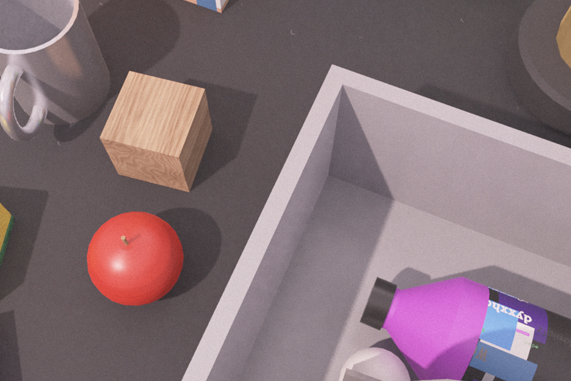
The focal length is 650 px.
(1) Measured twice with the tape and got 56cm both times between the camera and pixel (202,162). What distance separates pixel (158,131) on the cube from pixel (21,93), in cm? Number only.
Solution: 12.8
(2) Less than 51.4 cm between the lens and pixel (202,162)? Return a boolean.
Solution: false
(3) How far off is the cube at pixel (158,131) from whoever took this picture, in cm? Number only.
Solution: 50
